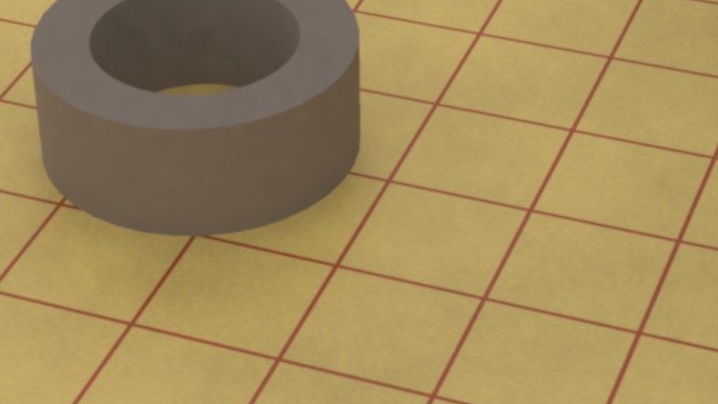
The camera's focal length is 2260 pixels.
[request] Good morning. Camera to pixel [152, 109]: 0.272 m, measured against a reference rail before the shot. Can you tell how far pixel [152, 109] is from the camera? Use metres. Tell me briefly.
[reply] 0.272 m, as you mentioned.
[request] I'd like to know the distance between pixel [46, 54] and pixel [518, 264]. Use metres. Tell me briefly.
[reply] 0.065 m
